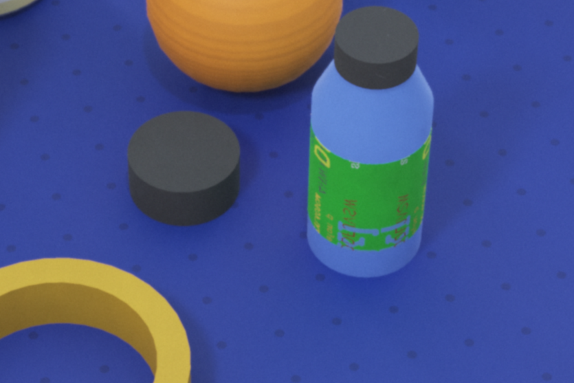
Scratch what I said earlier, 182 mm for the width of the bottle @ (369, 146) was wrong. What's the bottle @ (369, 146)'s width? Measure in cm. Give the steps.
Depth ≈ 78.7 cm
Opposite edges: (310, 137), (430, 145)
Size in pixels = √((430 − 310)² + (145 − 137)²) = 120 px
Focal length ≈ 2130 px
Physical size = depth × size in pixels ÷ focal length = 78.7 × 120 ÷ 2130 = 4.4 cm
